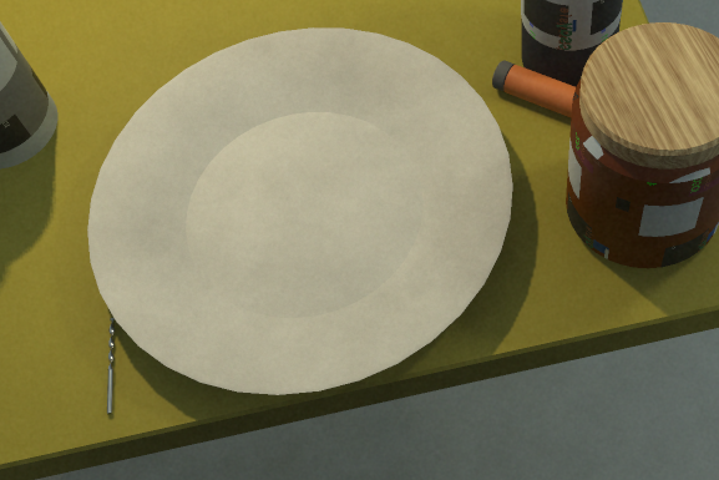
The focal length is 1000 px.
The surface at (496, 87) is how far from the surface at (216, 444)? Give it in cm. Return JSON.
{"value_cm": 72.4}
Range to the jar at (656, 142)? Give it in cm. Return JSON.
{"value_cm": 46.1}
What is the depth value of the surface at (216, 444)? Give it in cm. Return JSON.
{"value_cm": 120.7}
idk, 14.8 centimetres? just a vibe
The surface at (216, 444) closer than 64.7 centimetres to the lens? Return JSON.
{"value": false}
